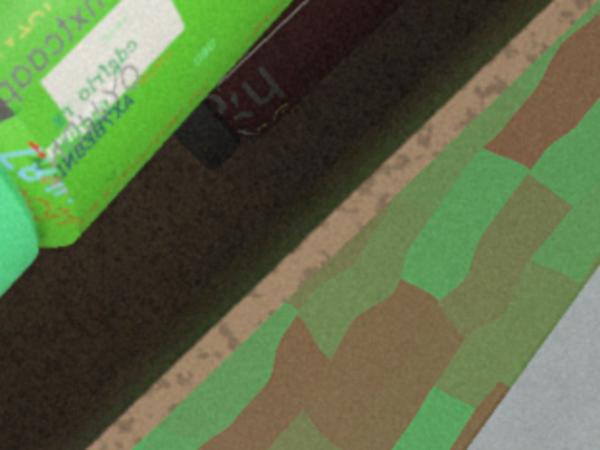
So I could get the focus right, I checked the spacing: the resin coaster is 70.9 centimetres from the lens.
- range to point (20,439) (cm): 40.4
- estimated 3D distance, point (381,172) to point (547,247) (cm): 23.6
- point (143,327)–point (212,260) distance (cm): 3.4
